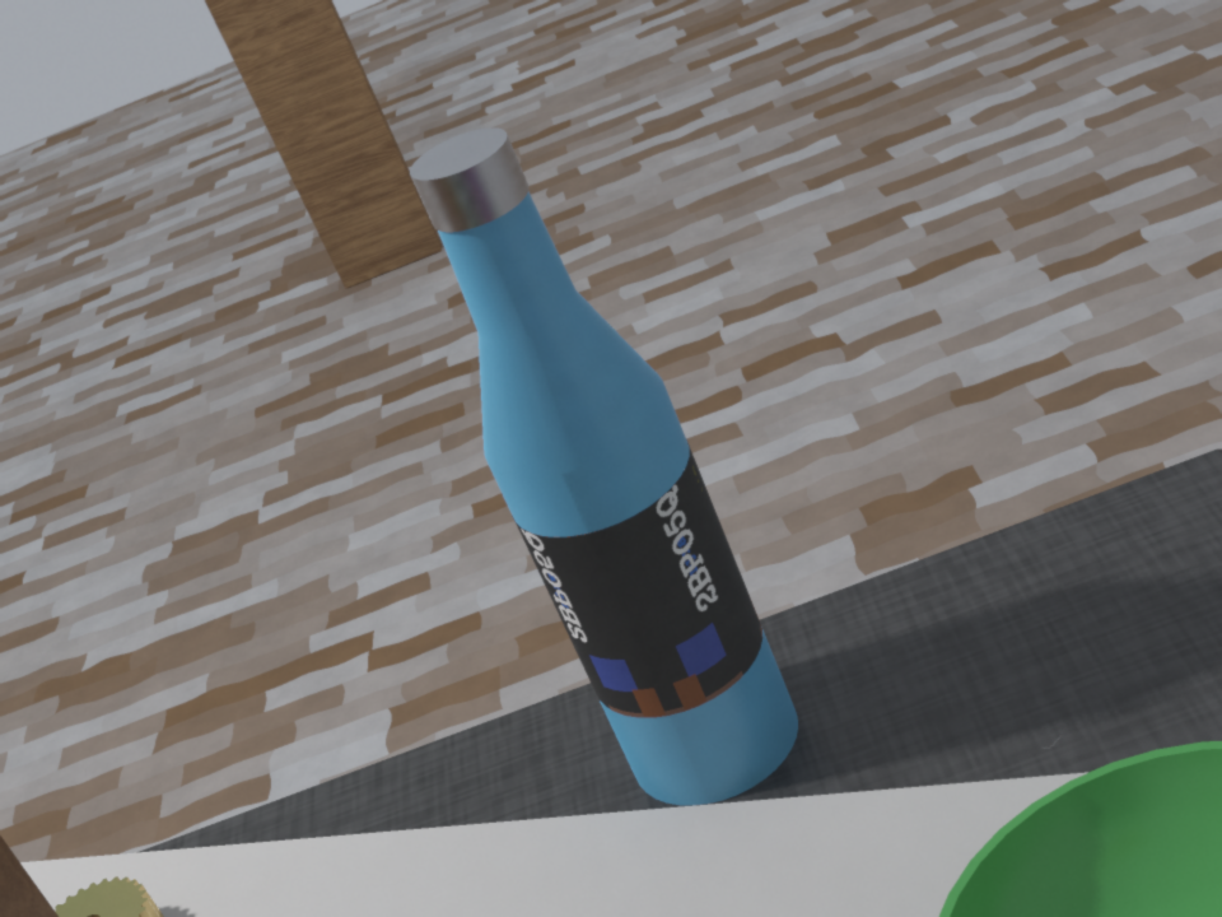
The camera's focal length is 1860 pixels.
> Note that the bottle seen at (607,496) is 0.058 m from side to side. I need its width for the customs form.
0.058 m wide.
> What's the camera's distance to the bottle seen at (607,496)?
It's 0.559 m away.
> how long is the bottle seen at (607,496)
It's 0.236 m long.
